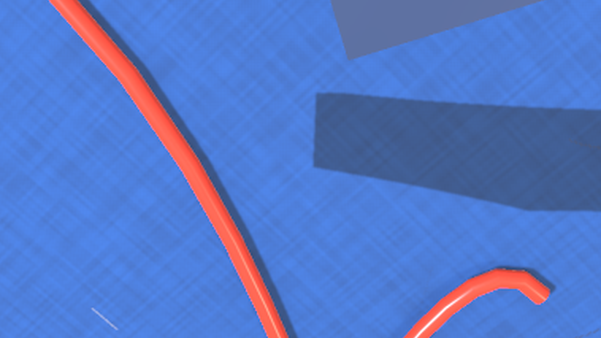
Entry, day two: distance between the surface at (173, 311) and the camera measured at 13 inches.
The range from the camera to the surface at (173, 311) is 13 inches.
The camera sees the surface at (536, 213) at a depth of 12.4 inches.
